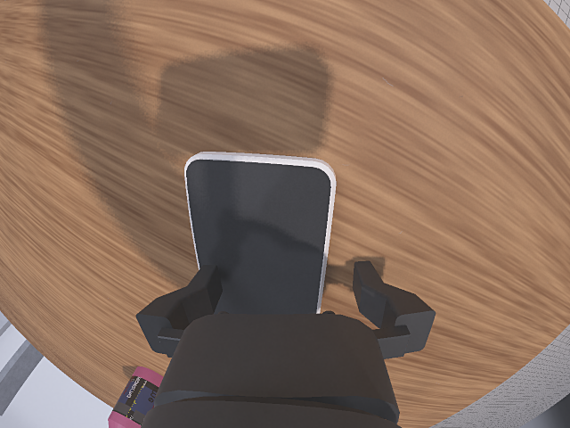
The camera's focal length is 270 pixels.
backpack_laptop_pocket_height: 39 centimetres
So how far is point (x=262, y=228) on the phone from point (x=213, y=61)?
7.9 centimetres
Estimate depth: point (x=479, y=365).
15.9 centimetres
